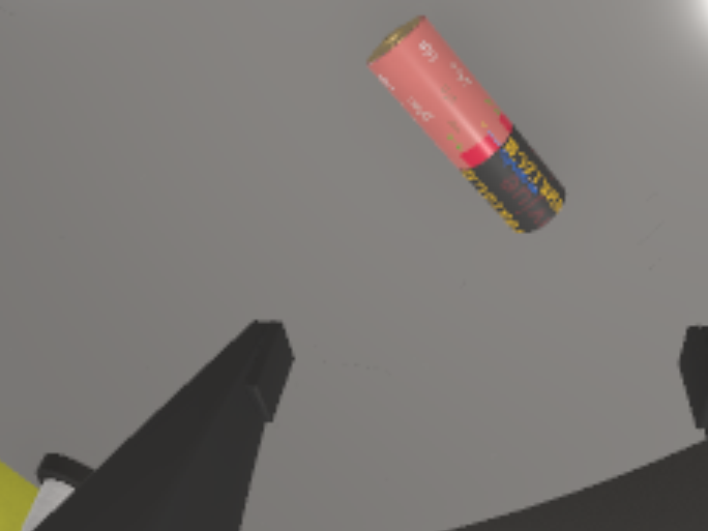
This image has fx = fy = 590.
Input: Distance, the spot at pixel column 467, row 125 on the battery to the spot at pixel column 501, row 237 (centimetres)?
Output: roughly 5.9 centimetres
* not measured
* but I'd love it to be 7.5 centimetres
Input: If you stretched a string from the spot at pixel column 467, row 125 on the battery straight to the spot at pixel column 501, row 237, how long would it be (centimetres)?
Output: roughly 5.9 centimetres
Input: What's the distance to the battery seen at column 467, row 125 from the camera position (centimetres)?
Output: roughly 15.4 centimetres
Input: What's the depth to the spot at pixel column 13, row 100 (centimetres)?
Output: roughly 21.5 centimetres
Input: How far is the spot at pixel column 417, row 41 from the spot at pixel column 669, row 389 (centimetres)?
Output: roughly 19.8 centimetres
